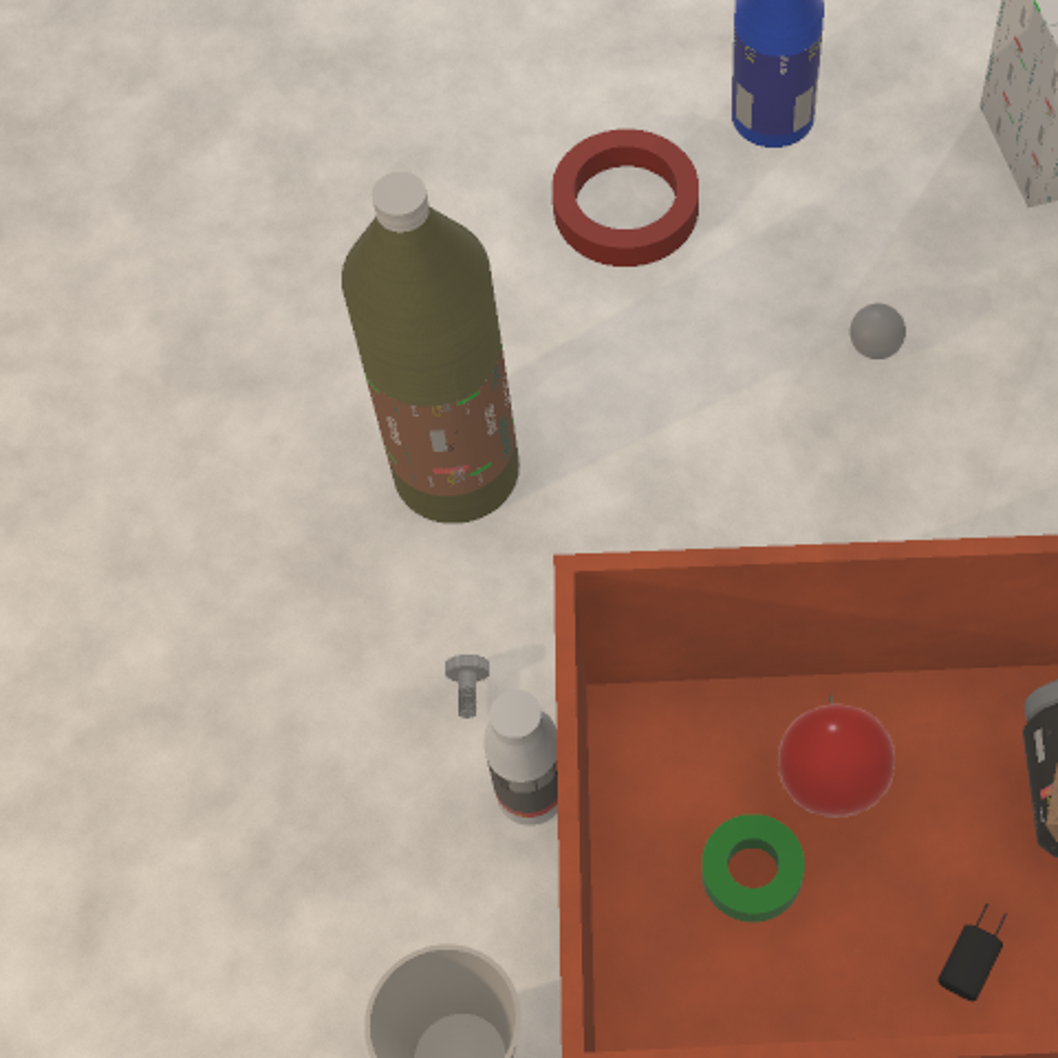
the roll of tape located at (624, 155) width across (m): 0.11
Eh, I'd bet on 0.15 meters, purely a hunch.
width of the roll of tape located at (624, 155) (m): 0.11
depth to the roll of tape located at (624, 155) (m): 1.48
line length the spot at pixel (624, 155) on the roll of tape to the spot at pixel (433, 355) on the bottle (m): 0.38
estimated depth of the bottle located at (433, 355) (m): 1.16
